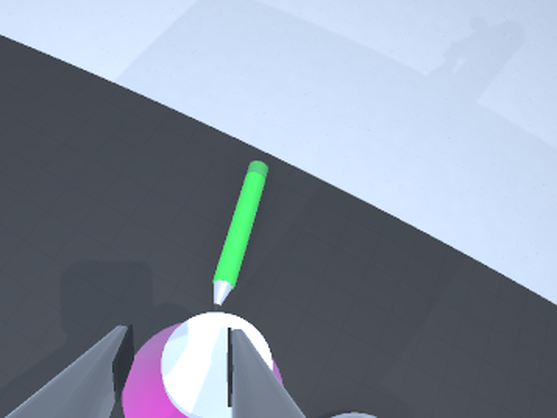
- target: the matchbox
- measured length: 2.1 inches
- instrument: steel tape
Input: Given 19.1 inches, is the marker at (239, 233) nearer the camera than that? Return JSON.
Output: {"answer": true}
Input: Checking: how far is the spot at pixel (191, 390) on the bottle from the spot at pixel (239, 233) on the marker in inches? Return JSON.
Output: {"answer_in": 9.5}
